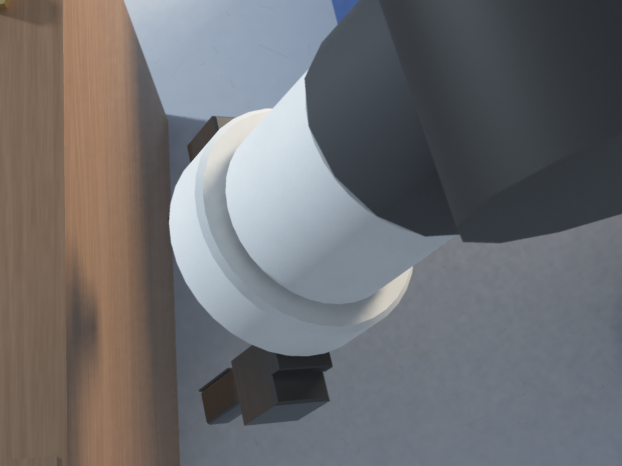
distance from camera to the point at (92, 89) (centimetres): 46.8
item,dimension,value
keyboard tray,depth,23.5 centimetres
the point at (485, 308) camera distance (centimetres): 72.8
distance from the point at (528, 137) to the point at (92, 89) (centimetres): 28.5
